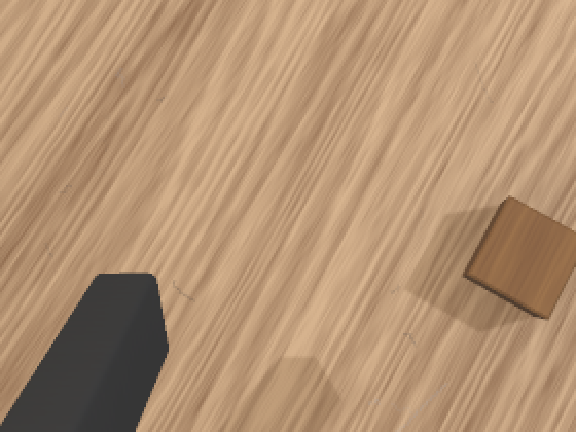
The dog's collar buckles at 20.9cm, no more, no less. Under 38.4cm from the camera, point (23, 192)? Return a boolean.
True
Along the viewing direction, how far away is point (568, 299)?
21.2cm
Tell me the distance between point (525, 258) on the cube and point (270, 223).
7.8cm
